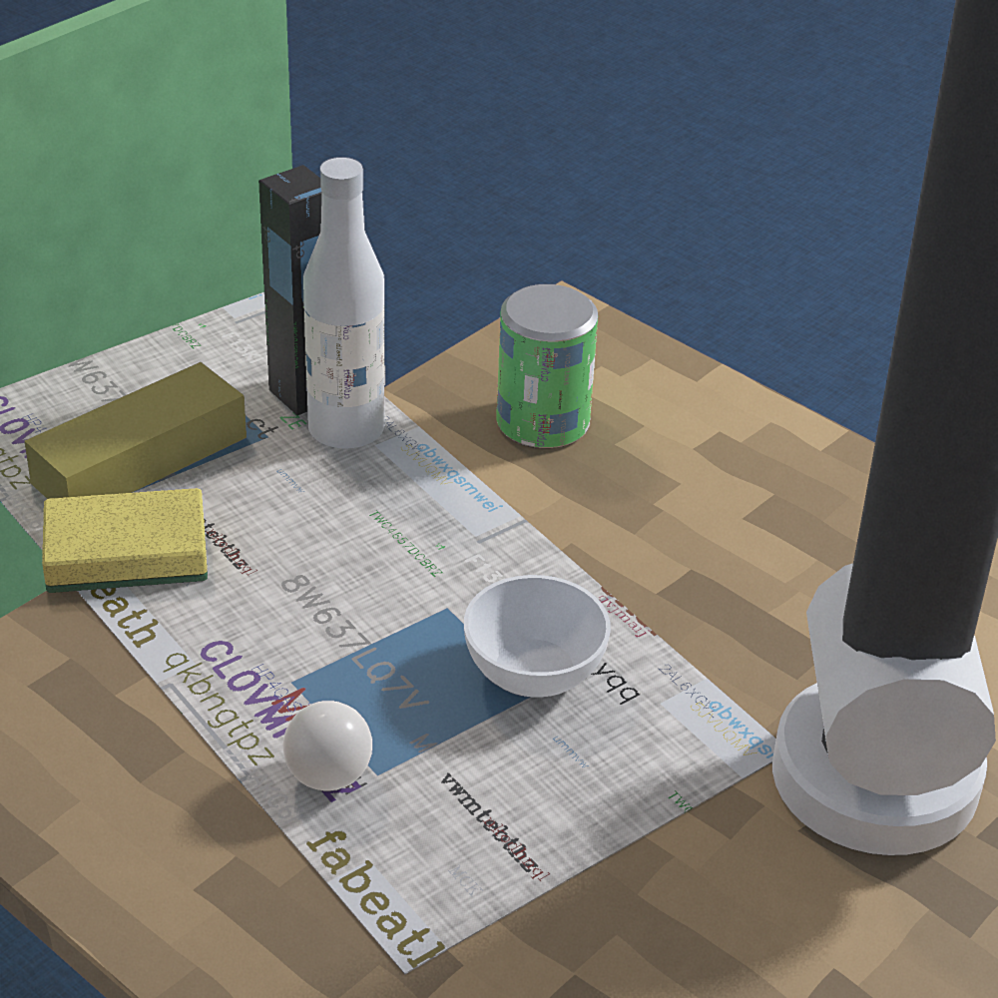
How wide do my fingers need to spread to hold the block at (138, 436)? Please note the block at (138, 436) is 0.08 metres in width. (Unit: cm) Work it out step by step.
Real span = 8.0 cm (as stated)
So the width is 8.0 cm.
